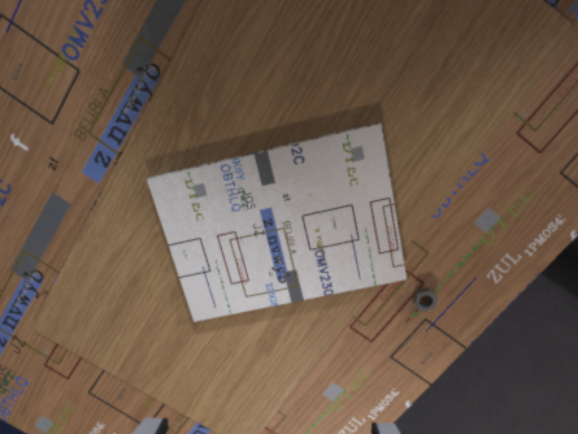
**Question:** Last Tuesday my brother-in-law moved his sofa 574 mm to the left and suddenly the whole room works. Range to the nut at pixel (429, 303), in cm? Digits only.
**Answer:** 39

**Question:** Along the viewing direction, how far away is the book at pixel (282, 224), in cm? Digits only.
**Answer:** 37.4

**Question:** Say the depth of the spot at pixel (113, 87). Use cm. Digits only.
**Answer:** 36.8

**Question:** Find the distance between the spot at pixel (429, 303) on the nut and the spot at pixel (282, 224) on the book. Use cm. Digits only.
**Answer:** 15.9

